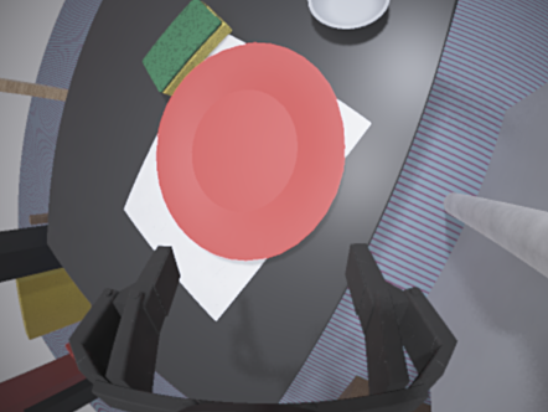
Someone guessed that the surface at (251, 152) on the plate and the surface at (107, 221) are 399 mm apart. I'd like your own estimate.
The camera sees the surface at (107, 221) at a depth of 402 mm.
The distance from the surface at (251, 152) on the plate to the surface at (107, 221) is 293 mm.
